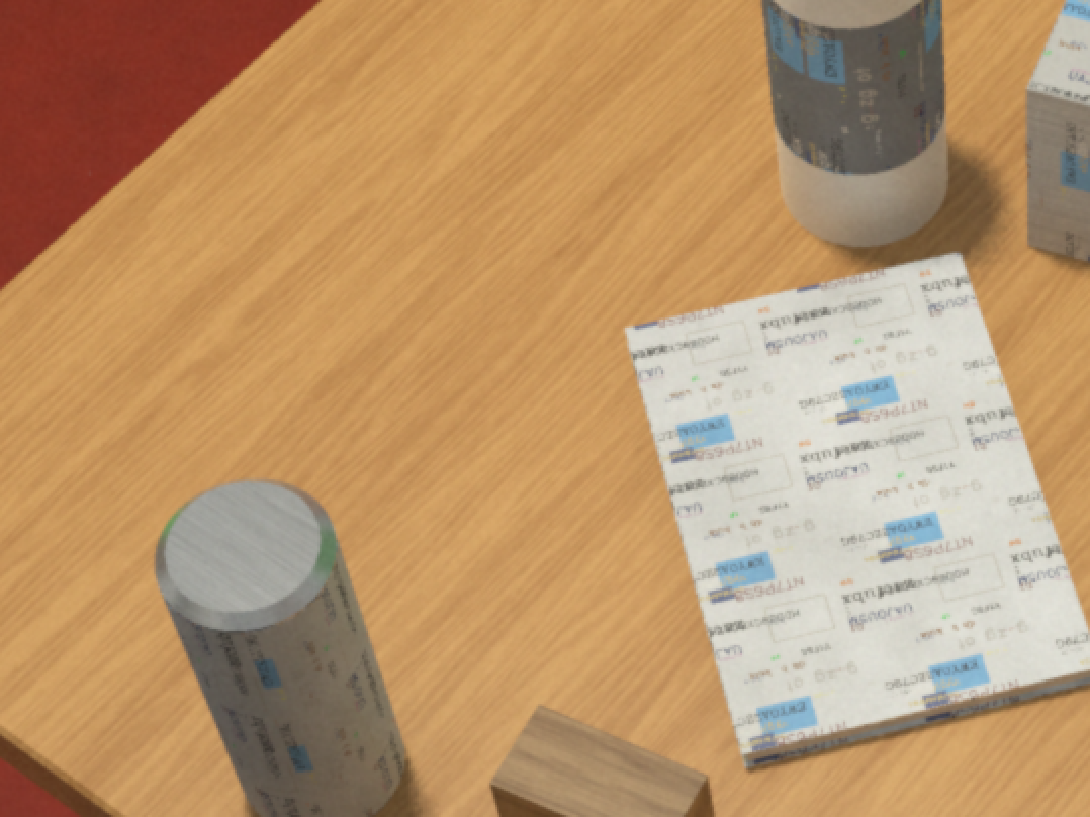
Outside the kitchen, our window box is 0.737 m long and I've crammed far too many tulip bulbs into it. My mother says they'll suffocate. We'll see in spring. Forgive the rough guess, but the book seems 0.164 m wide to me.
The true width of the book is 0.12 m.
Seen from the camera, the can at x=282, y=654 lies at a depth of 1.025 m.
